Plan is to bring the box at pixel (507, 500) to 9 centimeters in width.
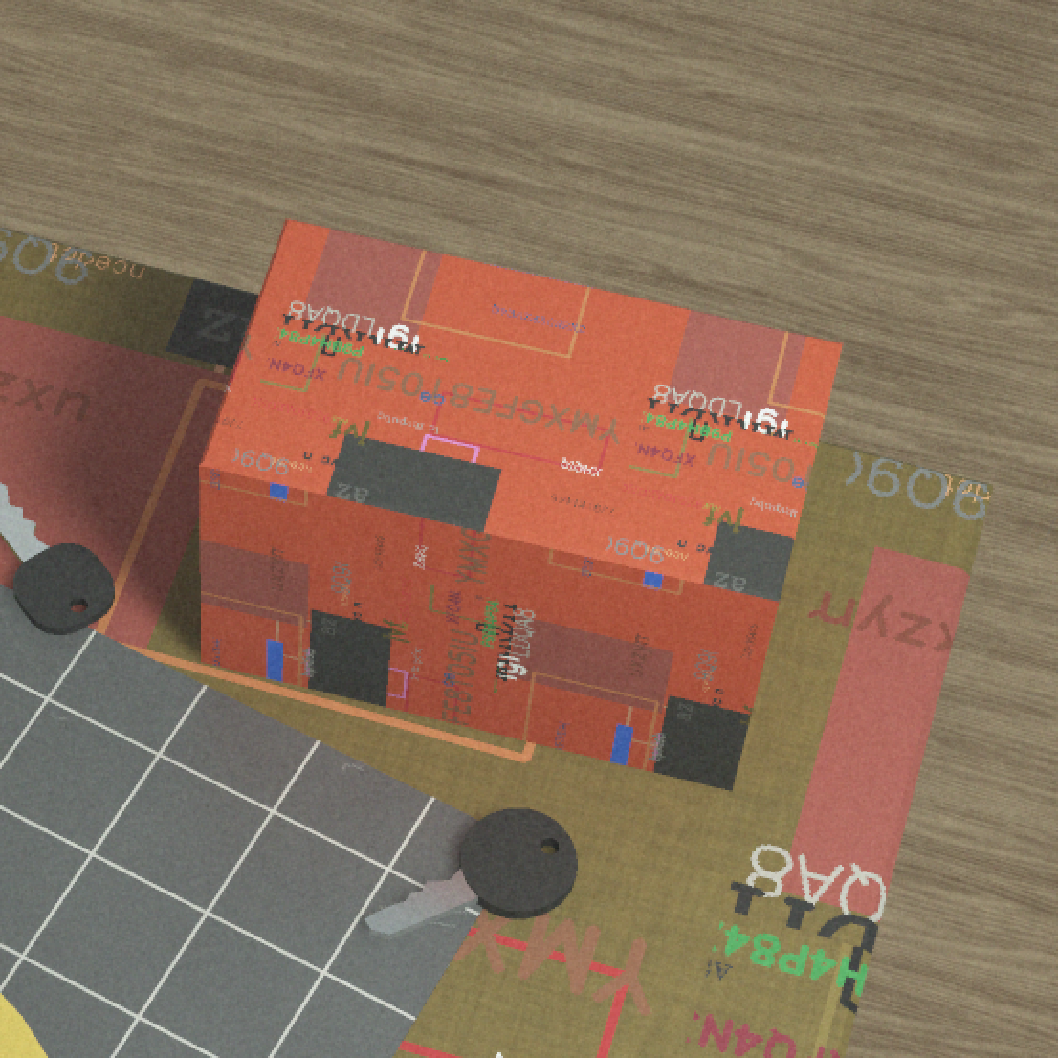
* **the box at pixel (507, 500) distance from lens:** 72 centimeters
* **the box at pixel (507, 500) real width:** 12 centimeters
